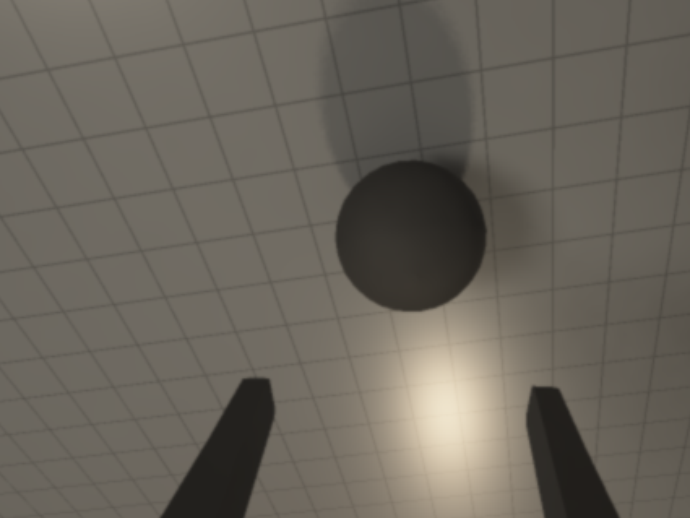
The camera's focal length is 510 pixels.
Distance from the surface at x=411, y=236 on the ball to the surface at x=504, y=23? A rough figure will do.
Estimated: 8 cm.
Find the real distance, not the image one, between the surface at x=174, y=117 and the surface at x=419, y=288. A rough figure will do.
I'd say 12 cm.
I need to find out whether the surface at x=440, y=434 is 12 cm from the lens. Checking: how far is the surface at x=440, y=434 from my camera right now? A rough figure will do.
That's 29 cm.
